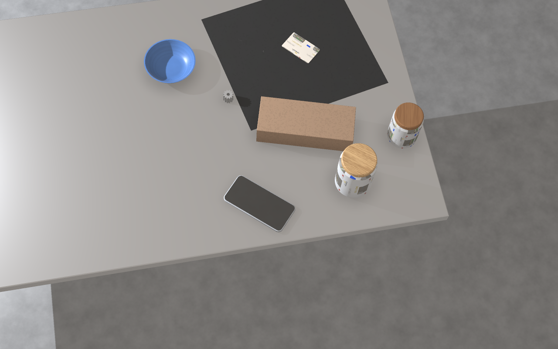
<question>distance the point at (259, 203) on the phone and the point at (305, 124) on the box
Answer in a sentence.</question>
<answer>The Euclidean distance from the point at (259, 203) on the phone to the point at (305, 124) on the box measures 22 centimeters.</answer>
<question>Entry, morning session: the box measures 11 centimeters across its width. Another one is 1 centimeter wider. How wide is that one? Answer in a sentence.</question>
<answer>That comes to 12 centimeters.</answer>
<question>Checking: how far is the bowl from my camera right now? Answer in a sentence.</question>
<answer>The distance from the camera to the bowl is 222 centimeters.</answer>
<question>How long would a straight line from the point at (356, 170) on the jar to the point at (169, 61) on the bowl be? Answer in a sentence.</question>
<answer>The distance from the point at (356, 170) on the jar to the point at (169, 61) on the bowl is 59 centimeters.</answer>
